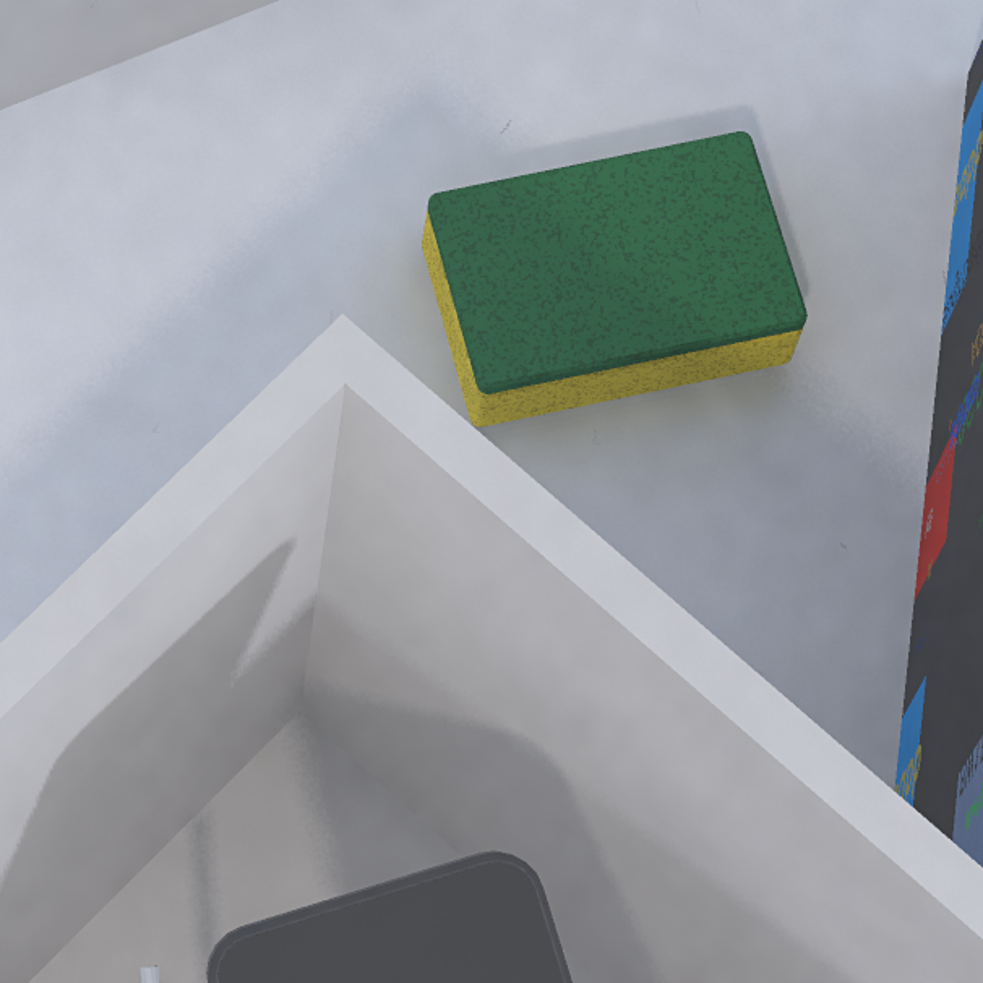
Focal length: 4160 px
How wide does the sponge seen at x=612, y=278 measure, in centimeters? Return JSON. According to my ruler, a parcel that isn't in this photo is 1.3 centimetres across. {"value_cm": 6.3}
